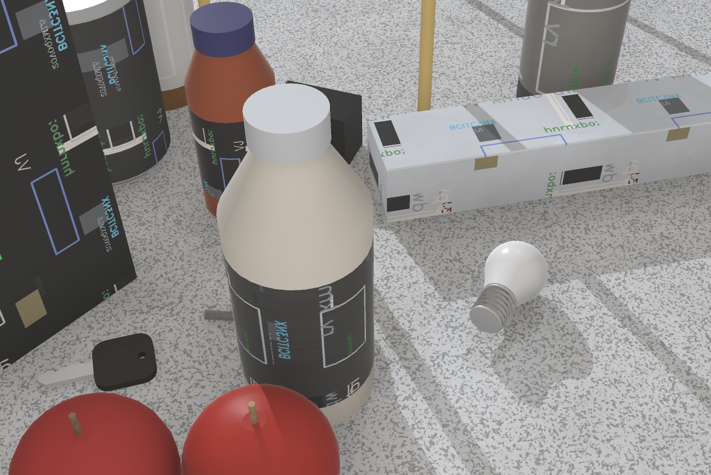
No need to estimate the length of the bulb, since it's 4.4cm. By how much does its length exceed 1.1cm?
3.3cm
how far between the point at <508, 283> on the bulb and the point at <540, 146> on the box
8.5cm
